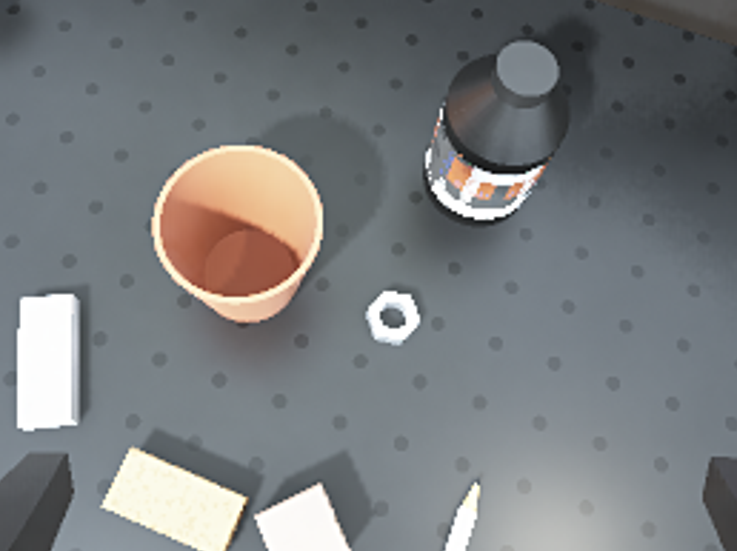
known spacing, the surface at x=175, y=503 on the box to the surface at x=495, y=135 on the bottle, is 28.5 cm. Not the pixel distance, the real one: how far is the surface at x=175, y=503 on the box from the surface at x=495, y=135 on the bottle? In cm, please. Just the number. 28.5
